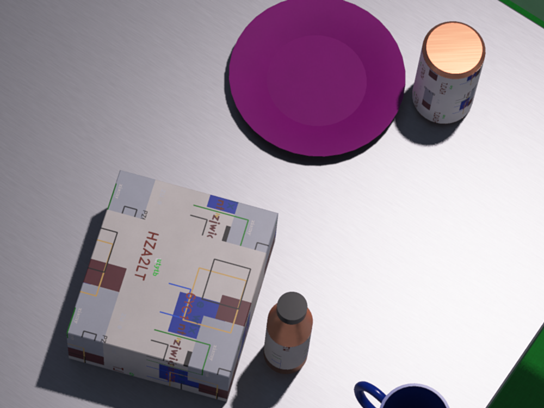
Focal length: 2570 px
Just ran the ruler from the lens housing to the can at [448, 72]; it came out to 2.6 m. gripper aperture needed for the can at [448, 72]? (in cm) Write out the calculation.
Distance ≈ 260.0 cm (as stated)
Edges: (417, 65), (478, 79)
Apparent span = √((478 − 417)² + (79 − 65)²) = 63 px
Physical span = distance × apparent span / focal length = 260.0 × 63 / 2570 = 6.4 cm
